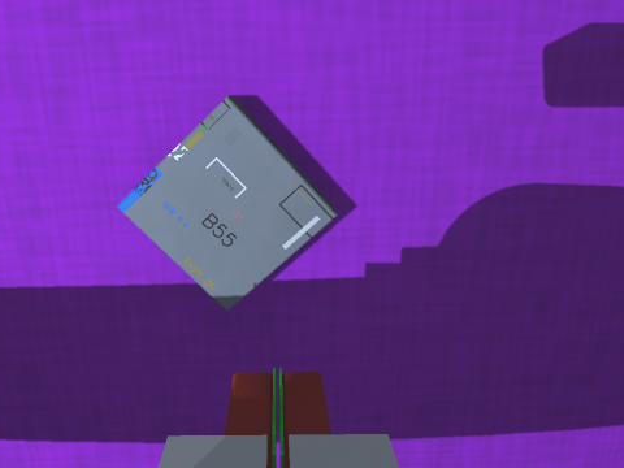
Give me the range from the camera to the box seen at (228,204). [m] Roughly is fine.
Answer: 0.22
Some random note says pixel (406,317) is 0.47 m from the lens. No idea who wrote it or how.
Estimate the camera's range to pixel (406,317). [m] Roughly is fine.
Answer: 0.27
